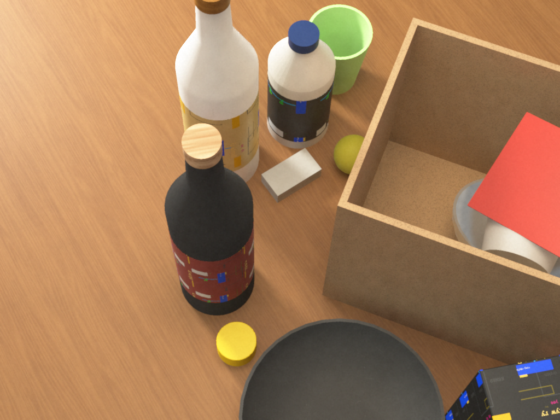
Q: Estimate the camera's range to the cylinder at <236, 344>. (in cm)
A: around 96 cm
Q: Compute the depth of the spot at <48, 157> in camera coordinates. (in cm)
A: around 106 cm
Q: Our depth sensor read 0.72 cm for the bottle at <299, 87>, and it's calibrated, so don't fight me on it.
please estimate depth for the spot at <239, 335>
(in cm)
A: around 96 cm
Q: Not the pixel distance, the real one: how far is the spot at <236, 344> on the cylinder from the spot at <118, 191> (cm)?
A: around 22 cm
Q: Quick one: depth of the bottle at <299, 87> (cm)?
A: I think there's been a mix-up: it looks like 96 cm, not 0.72 cm.
